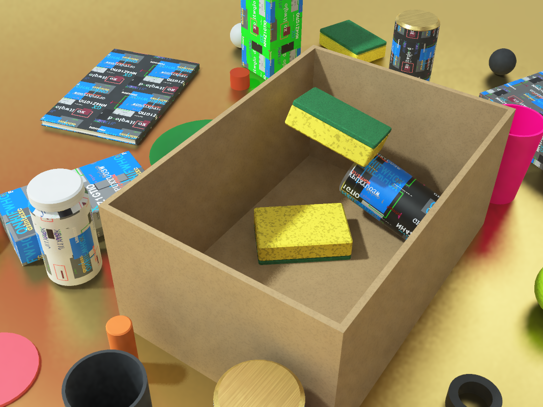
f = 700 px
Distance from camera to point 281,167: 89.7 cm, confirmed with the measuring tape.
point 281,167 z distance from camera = 89.7 cm
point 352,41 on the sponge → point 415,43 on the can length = 16.5 cm
